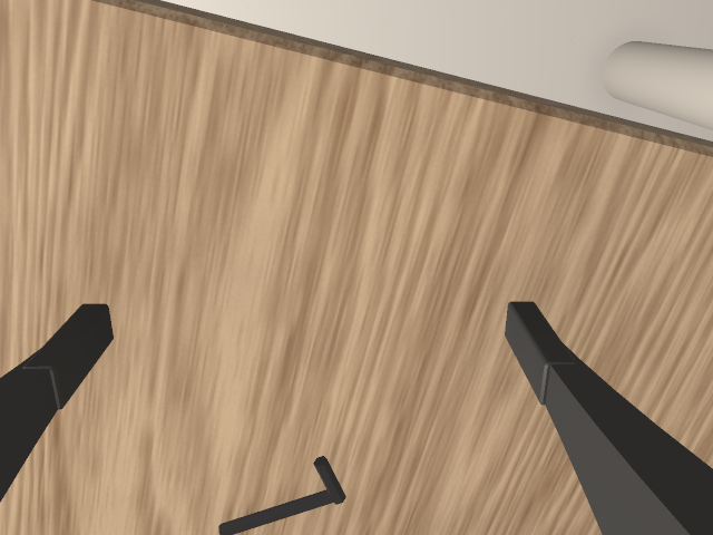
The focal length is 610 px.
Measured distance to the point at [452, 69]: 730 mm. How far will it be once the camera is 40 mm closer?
690 mm
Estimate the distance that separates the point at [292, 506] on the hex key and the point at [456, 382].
47 mm
